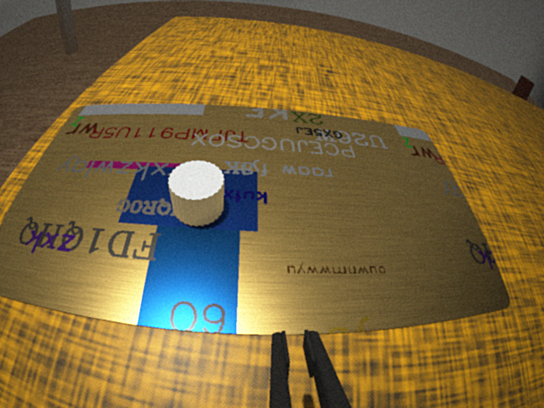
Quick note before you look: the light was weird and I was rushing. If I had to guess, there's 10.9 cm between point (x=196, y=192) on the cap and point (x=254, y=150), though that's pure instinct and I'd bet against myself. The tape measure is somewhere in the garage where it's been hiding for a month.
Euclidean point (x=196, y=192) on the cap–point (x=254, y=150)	9.3 cm.
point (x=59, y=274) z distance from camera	15.7 cm.
